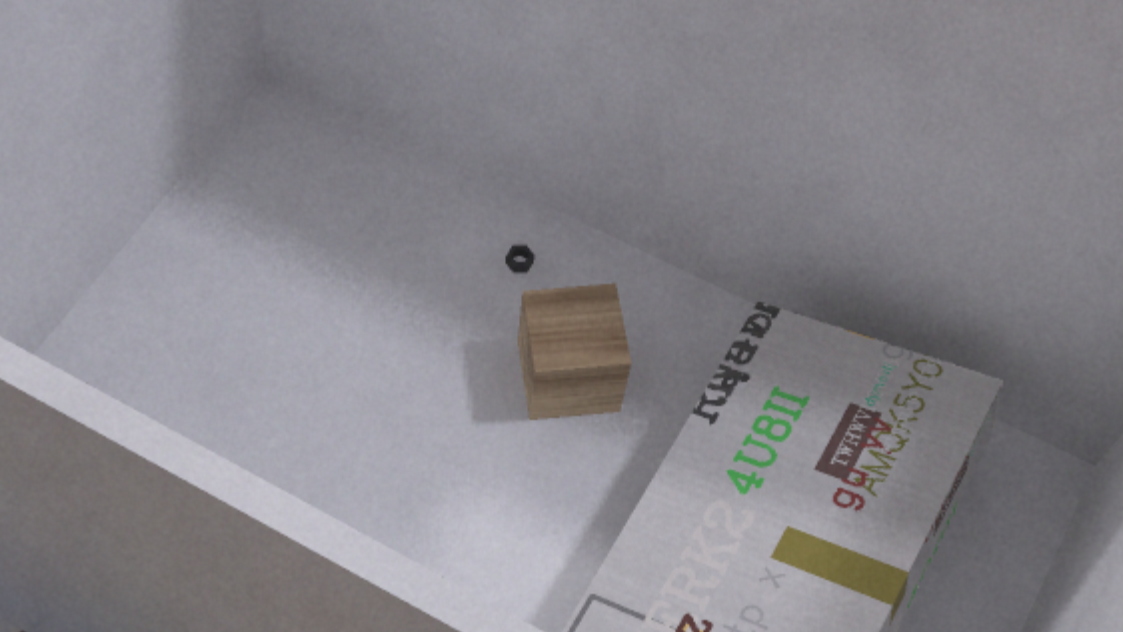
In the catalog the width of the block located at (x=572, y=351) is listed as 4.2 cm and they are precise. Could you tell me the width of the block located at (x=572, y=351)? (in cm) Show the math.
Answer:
True size ≈ 4.2 cm (from the question)
No estimate is needed, so the answer is 4.2 cm.
